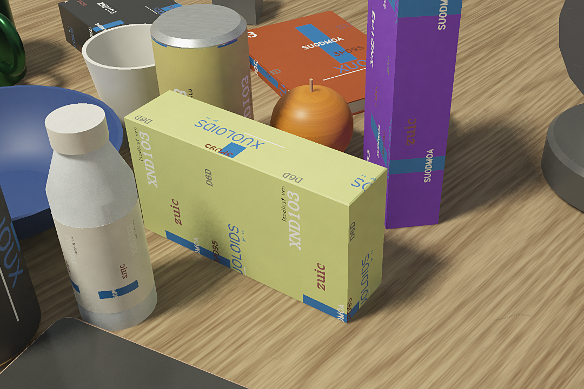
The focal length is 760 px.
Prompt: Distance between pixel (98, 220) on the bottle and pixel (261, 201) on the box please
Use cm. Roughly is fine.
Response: roughly 9 cm

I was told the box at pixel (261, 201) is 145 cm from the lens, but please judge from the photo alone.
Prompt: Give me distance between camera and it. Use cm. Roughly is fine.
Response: Around 45 cm.

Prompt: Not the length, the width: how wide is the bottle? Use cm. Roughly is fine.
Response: Just about 5 cm.

